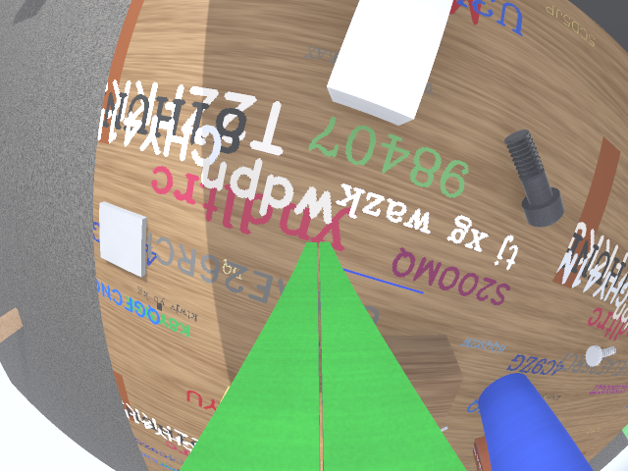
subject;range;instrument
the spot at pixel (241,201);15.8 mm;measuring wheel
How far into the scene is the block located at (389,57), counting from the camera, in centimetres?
9.3 cm

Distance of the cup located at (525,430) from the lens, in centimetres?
11.9 cm

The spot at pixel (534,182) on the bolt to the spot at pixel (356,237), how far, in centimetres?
10.3 cm

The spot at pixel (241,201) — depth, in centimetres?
15.8 mm can't be right. It looks like about 15.8 cm.

